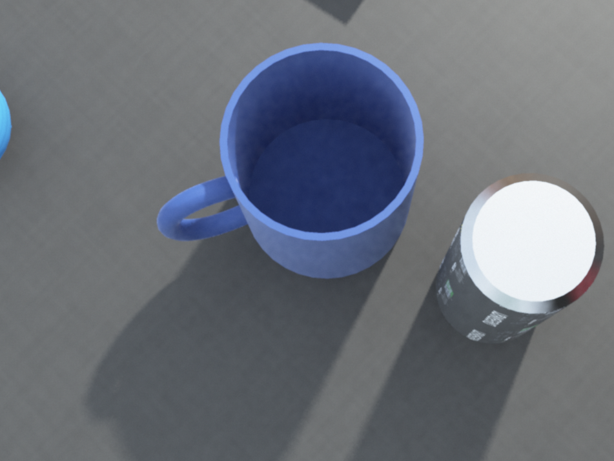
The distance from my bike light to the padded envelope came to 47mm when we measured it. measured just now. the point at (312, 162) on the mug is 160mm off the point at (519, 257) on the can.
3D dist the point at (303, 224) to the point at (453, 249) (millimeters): 114
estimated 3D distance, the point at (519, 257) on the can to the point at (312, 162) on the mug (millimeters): 160
